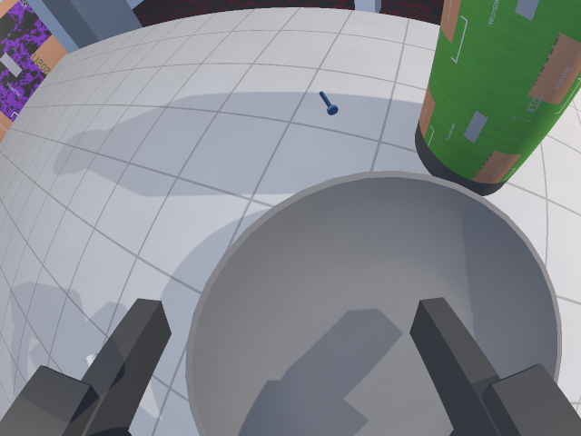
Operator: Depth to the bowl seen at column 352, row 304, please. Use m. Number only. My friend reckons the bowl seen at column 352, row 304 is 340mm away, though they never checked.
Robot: 0.113
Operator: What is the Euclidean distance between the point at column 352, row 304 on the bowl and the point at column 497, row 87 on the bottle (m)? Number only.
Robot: 0.104
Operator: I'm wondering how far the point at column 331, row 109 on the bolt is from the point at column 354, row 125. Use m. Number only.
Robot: 0.017
